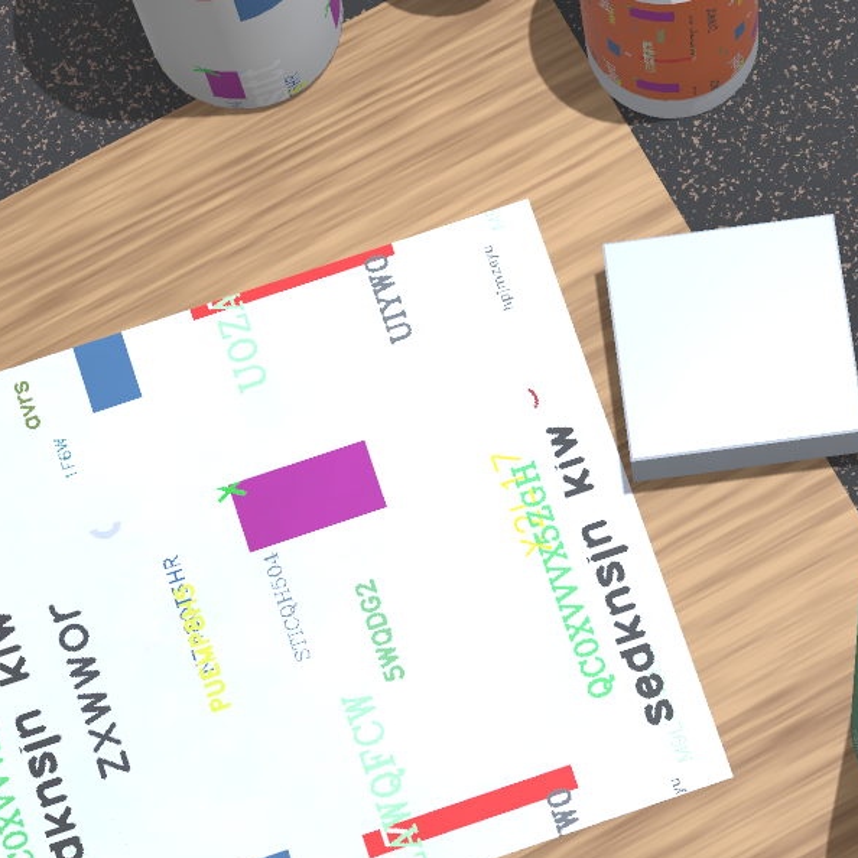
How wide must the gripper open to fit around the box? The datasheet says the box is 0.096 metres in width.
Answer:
0.096 metres
